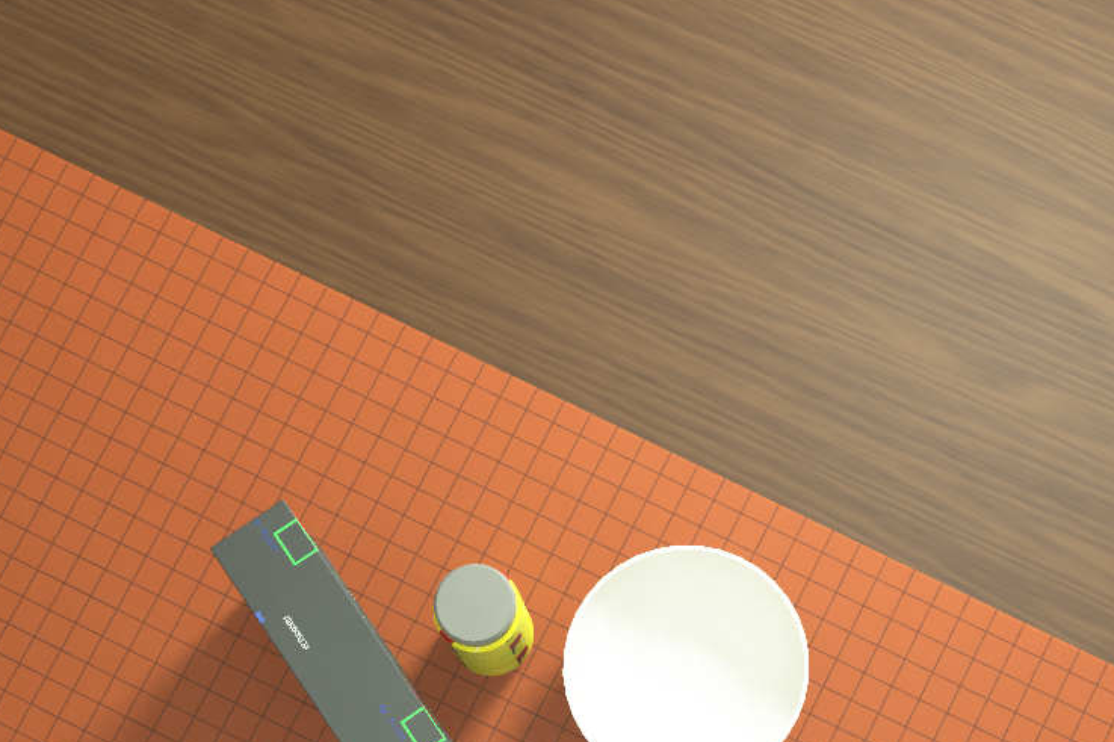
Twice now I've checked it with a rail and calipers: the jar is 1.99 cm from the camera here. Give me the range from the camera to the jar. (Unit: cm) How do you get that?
1.99 cm can't be right, so I'll go by the picture.
Physical size ≈ 5.8 cm
Opposite edges: (447, 643), (519, 595)
Size in the image = √((519 - 447)² + (643 - 595)²) = 87 px
Focal length ≈ 2920 px
Depth = focal length × physical size / size in the image = 2920 × 5.8 / 87 = 194.7 cm
